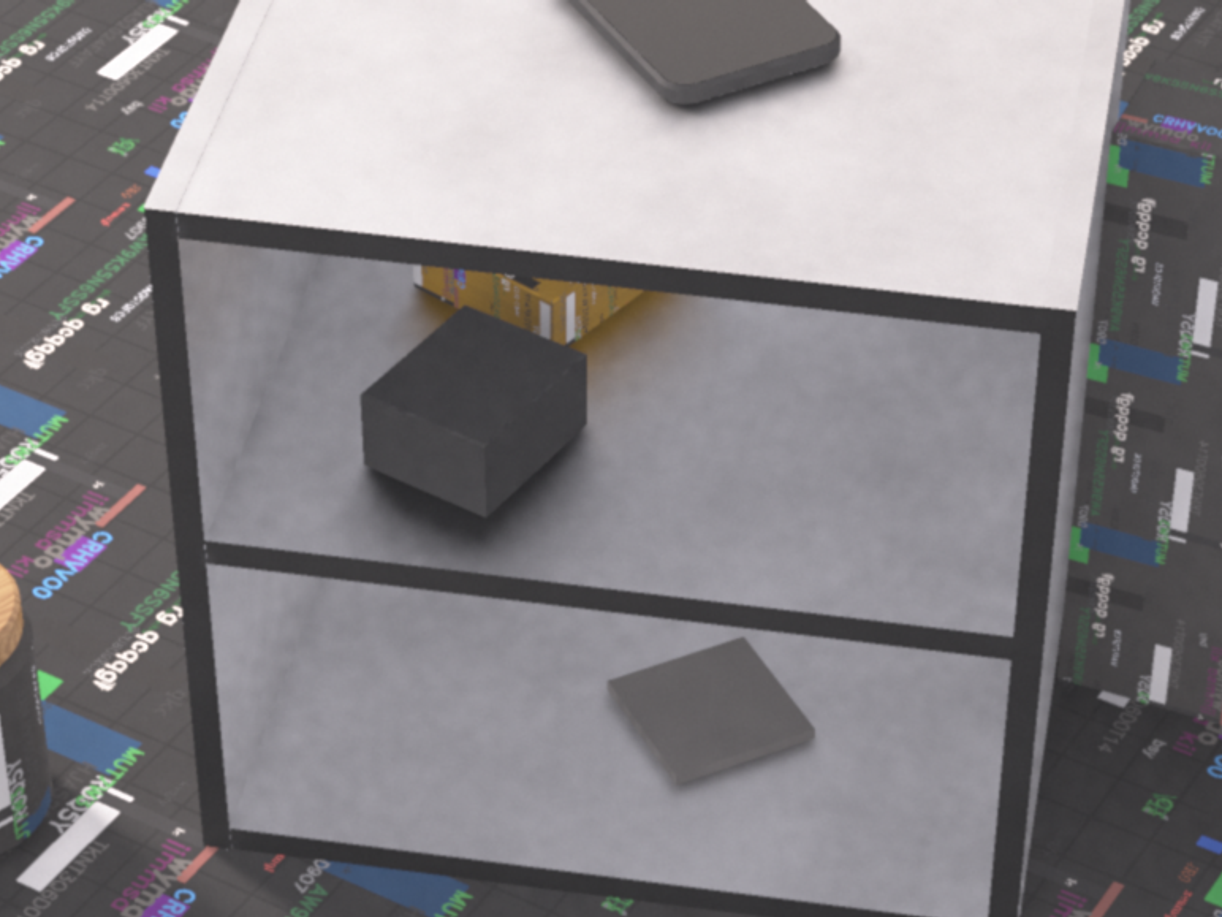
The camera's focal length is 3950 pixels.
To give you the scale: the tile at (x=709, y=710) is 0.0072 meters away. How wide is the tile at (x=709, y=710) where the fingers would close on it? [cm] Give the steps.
0.0072 meters can't be right, so I'll go by the picture.
Depth ≈ 159.9 cm
Opposite edges: (640, 733), (780, 686)
Size in the image = √((780 - 640)² + (733 - 686)²) = 148 px
True size = depth × size in the image / focal length = 159.9 × 148 / 3950 = 6.0 cm
